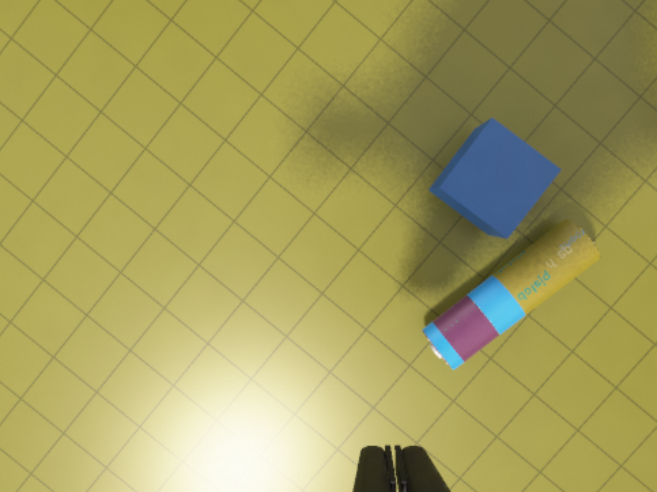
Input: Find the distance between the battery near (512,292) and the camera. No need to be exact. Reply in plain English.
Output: I'd estimate 21 centimetres.
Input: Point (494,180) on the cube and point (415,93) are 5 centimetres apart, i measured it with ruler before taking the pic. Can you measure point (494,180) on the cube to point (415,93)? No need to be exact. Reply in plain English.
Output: Straight line: 5 centimetres.
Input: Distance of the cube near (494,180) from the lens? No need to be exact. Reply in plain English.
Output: The camera is 20 centimetres from the cube near (494,180).
